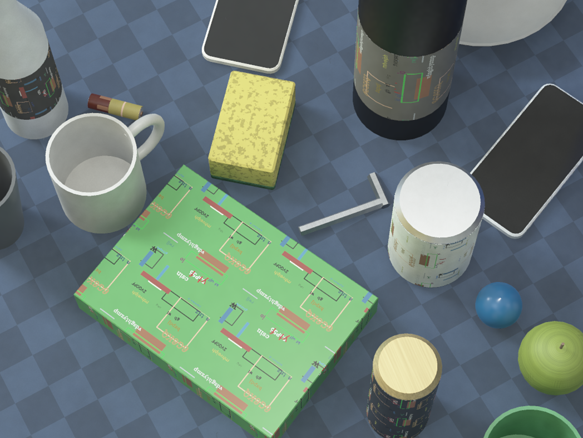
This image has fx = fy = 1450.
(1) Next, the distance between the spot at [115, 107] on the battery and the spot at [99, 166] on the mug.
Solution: The Euclidean distance from the spot at [115, 107] on the battery to the spot at [99, 166] on the mug measures 5.8 cm.
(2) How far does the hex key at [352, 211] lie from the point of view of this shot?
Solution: The hex key at [352, 211] is at a depth of 129.9 cm.
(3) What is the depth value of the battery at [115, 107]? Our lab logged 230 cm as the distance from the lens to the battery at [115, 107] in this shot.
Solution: In camera coordinates, the battery at [115, 107] has a depth of 230 cm.
